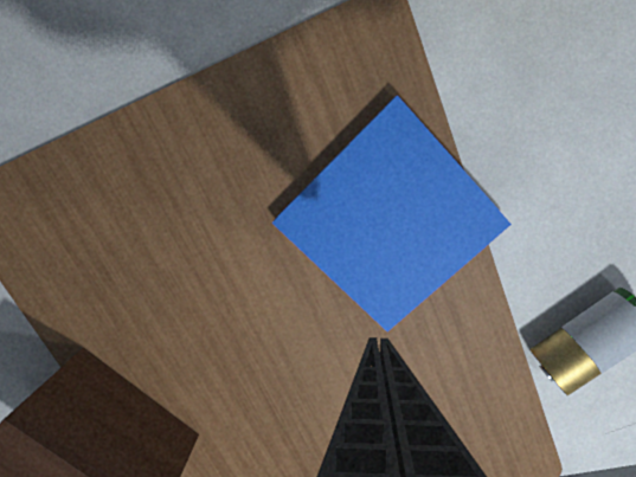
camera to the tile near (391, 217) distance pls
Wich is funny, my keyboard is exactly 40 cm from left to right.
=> 19 cm
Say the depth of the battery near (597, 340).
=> 18.7 cm
